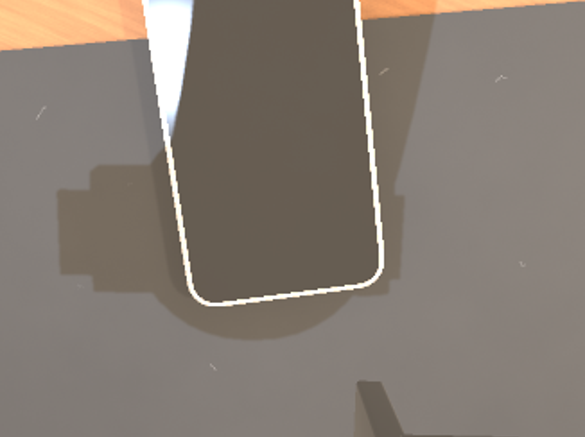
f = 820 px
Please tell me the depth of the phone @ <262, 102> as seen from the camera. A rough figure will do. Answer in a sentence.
It's roughly 29 centimeters from the lens.
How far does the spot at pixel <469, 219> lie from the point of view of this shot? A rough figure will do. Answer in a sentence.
It's roughly 31 centimeters from the lens.
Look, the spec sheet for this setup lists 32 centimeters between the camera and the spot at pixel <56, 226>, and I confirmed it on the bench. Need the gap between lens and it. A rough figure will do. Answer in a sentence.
It's 32 centimeters away.
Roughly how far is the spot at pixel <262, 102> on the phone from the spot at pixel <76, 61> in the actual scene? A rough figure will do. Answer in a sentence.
It comes to 7 centimeters.
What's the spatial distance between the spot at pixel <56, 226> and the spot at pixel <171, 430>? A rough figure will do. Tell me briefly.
10 centimeters
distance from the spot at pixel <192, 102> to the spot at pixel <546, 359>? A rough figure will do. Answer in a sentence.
It comes to 18 centimeters.
